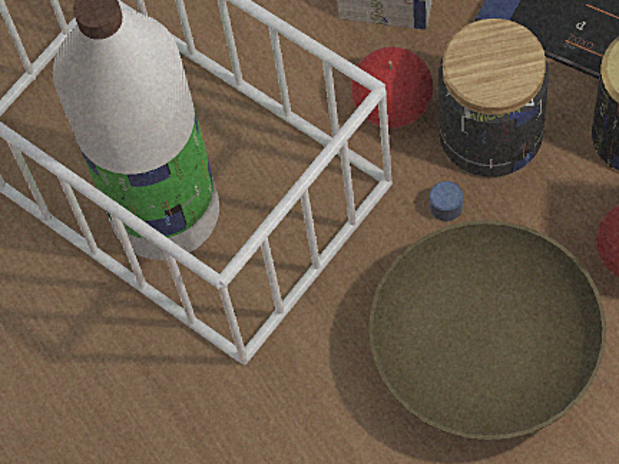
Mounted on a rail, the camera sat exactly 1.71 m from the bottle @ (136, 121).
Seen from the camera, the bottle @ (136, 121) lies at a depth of 1.71 m.
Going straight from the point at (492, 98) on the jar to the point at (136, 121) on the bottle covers 0.38 m.
